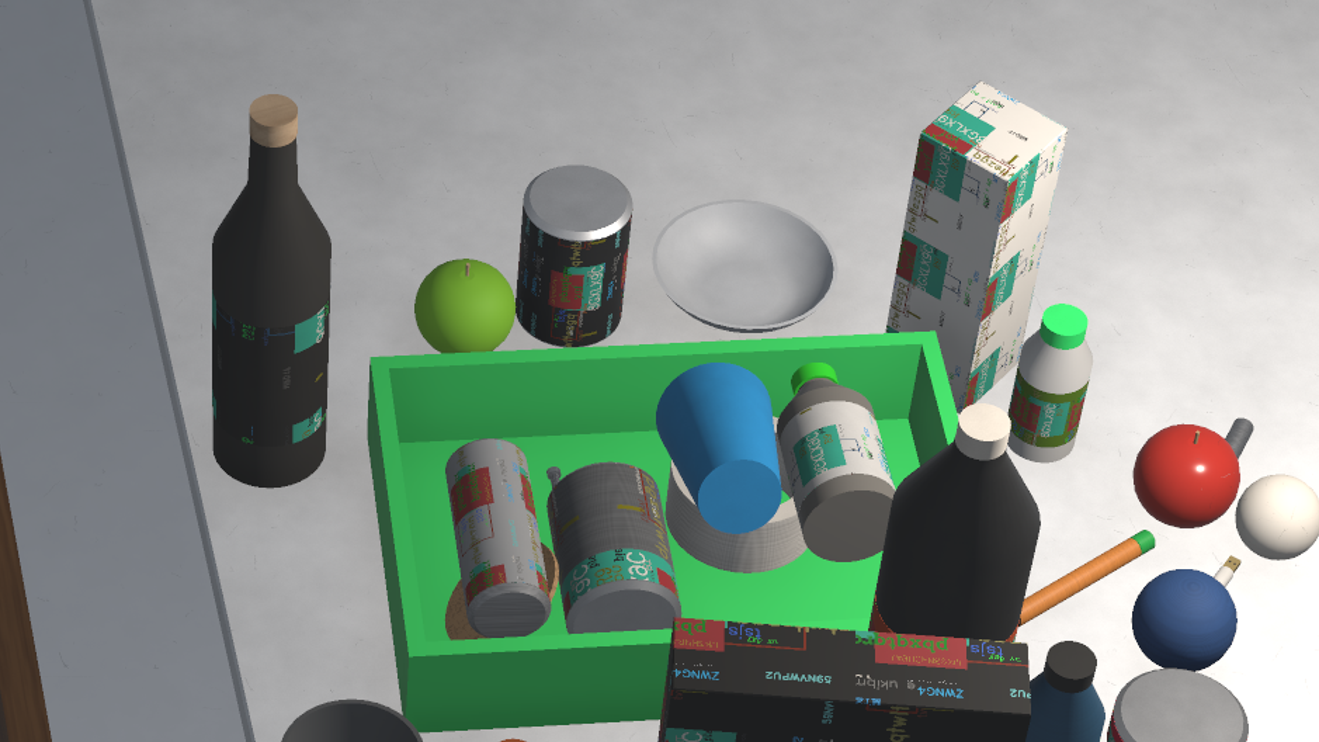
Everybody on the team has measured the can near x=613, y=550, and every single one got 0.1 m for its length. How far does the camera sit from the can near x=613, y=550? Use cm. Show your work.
True size ≈ 10.0 cm, as given
Edge pixels: (598, 462), (626, 630)
Size in the image = sqrt((626 - 598)^2 + (630 - 462)^2) = 170 px
Focal length ≈ 4010 px
Depth = focal length * true size / size in the image = 4010 * 10.0 / 170 = 235.9 cm
